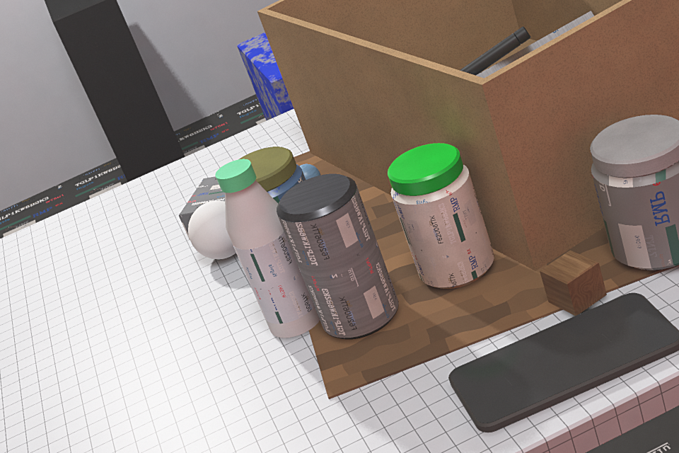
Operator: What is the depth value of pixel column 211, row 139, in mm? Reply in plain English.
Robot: I'd estimate 3738 millimeters.
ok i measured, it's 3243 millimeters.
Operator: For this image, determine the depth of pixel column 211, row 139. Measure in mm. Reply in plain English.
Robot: It's 3243 millimeters, as stated.
